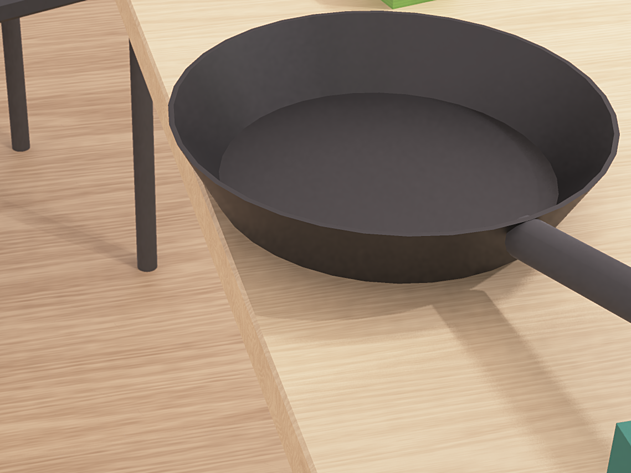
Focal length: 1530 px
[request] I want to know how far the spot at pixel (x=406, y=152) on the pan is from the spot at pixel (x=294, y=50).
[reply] 98 mm.
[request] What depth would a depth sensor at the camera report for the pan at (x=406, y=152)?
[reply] 864 mm.
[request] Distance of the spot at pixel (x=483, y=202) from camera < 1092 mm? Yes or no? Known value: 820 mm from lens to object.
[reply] Yes.
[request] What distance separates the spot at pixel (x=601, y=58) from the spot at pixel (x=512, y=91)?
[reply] 109 mm.
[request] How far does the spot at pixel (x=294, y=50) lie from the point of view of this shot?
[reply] 901 mm.
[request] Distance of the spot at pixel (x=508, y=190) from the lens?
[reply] 831 mm.
